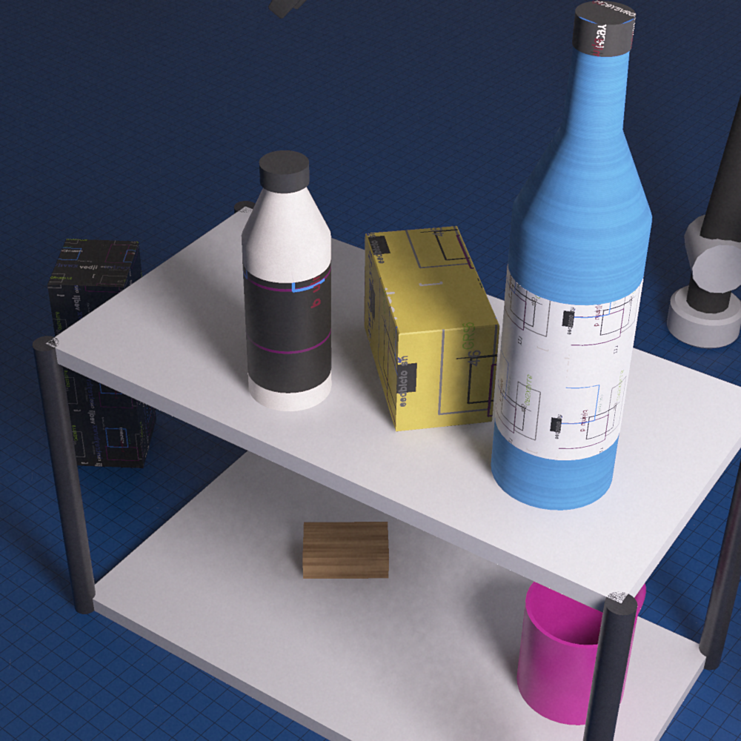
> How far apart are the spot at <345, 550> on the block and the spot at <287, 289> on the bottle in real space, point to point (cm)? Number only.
33.8
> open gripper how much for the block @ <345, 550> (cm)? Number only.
4.7
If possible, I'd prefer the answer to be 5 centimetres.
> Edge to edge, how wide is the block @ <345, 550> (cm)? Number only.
4.7
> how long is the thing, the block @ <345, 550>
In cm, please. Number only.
6.9
